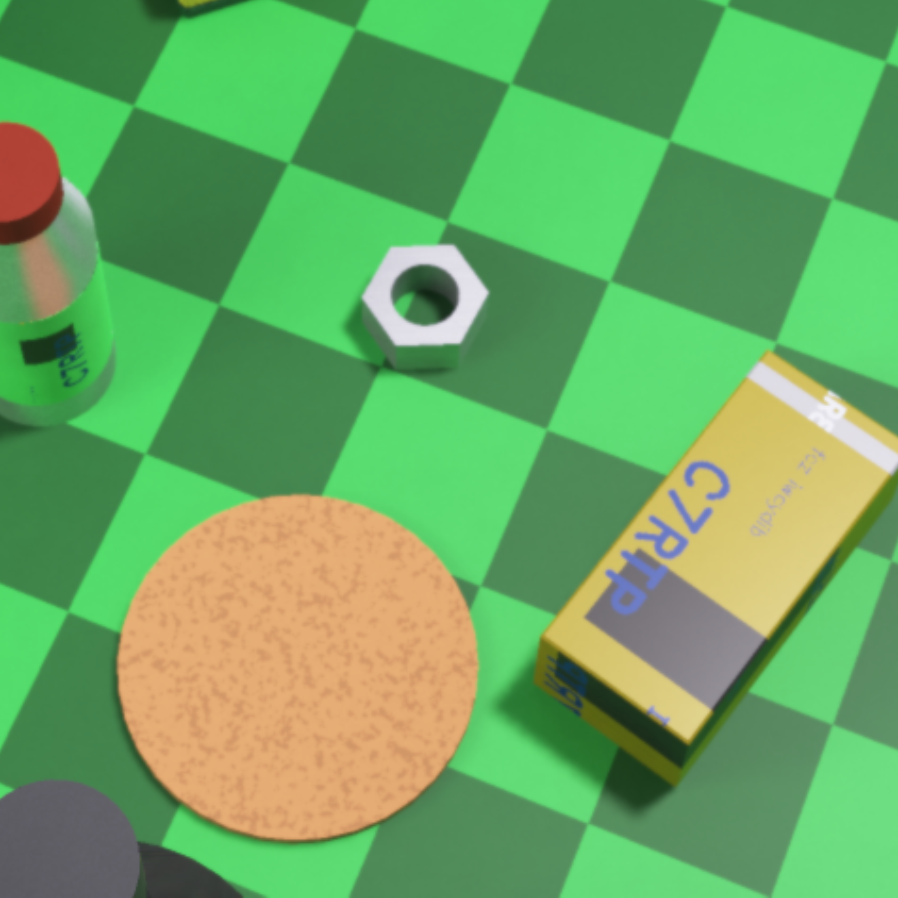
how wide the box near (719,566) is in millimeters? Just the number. 51
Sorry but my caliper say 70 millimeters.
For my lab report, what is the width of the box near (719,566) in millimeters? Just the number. 70
